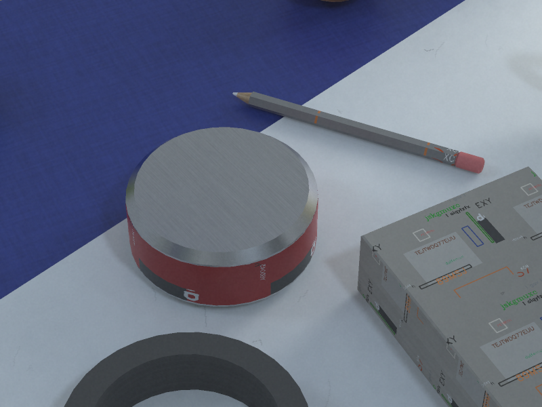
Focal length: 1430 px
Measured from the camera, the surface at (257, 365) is 57.3 centimeters away.
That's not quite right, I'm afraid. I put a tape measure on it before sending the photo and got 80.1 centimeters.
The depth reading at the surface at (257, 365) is 80.1 centimeters.
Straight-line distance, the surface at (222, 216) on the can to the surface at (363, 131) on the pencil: 15.4 centimeters.
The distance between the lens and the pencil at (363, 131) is 97 centimeters.
